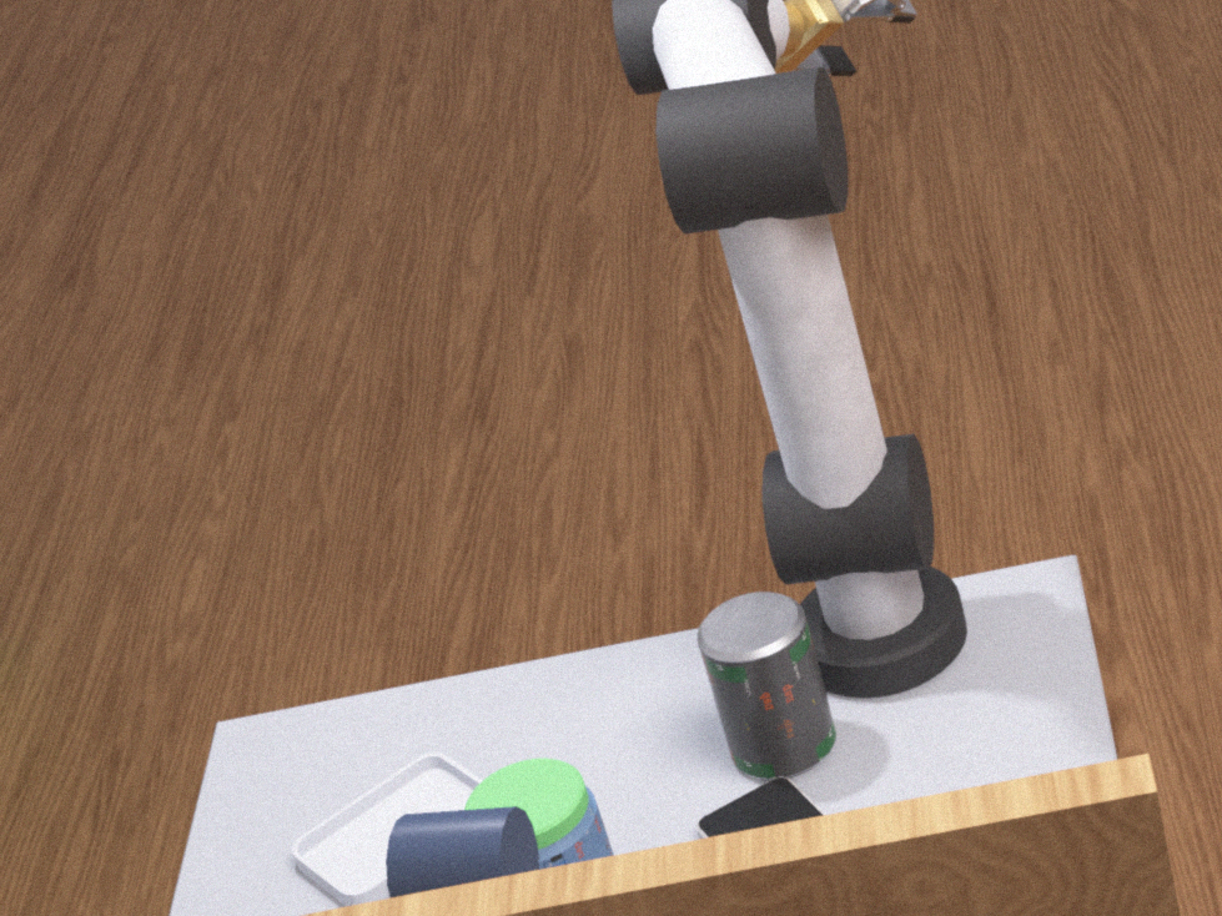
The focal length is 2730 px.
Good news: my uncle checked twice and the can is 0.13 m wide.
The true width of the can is 0.13 m.
